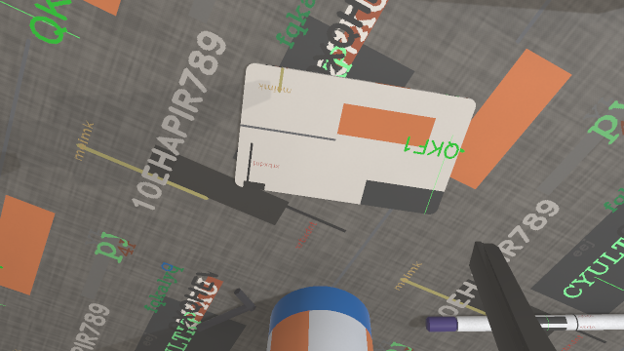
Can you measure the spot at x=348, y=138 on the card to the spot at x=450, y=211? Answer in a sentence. Going straight from the spot at x=348, y=138 on the card to the spot at x=450, y=211 covers 5.7 cm.
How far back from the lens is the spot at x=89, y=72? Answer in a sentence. The distance from the camera to the spot at x=89, y=72 is 18.6 cm.
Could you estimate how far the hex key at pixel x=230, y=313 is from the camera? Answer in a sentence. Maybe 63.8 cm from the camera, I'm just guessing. The distance between the lens and the hex key at pixel x=230, y=313 is 24.9 cm.
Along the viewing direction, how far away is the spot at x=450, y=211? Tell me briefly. The depth at the spot at x=450, y=211 is 21.7 cm.
